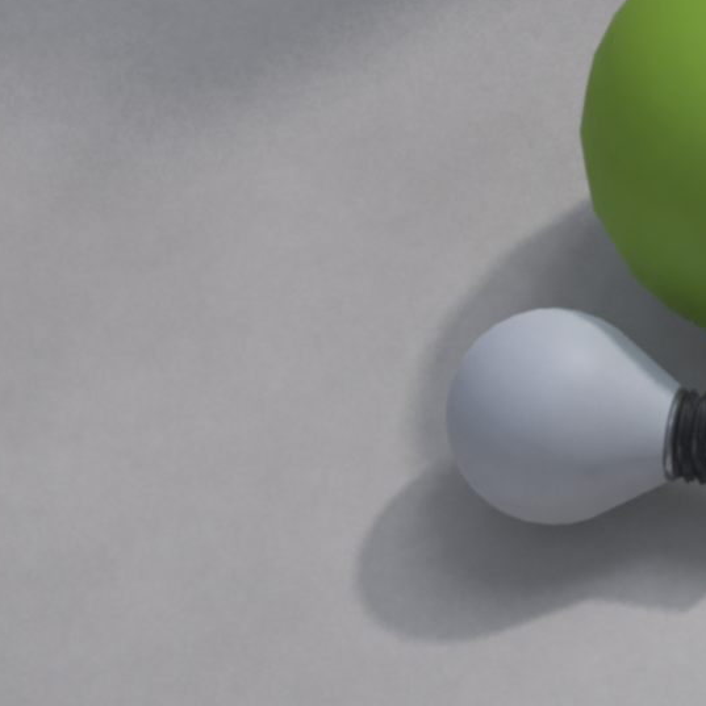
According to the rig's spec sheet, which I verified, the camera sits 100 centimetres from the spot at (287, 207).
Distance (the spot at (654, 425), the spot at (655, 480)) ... 1 centimetre
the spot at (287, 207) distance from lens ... 100 centimetres
